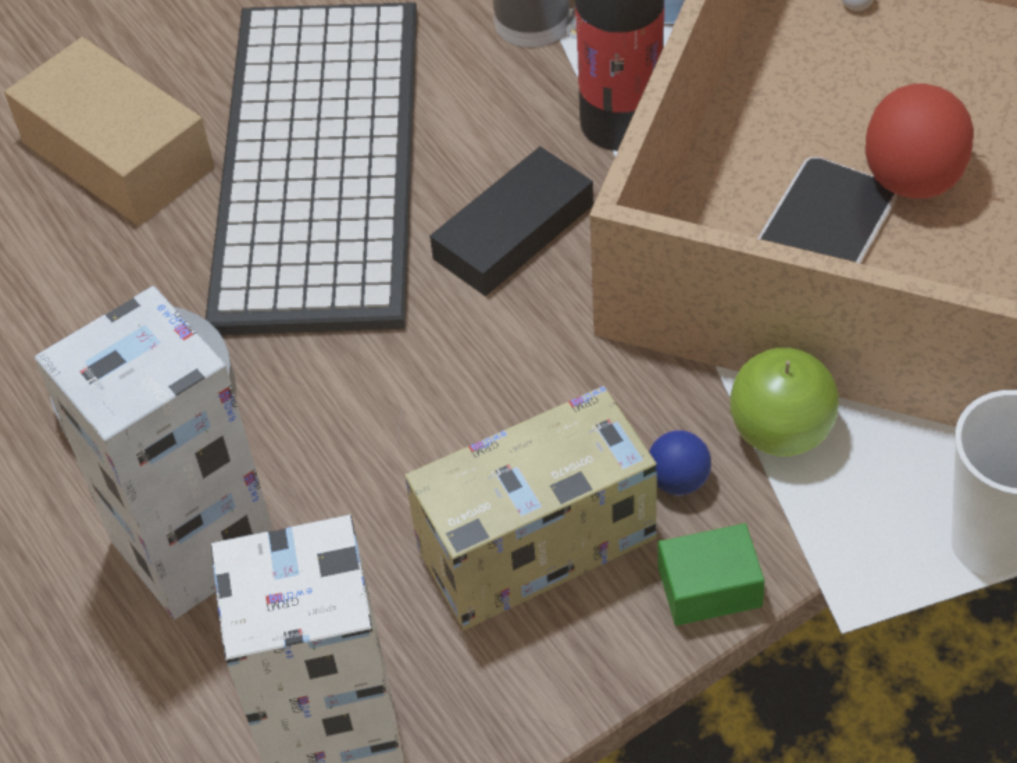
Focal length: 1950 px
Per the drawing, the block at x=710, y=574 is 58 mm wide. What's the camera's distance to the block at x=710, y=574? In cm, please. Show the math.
Real span ≈ 5.8 cm (as stated)
Endpoints: (663, 584), (759, 563)
Apparent span = √((759 - 663)² + (584 - 563)²) = 98 px
Distance = focal length × real span / apparent span = 1950 × 5.8 / 98 = 115.4 cm
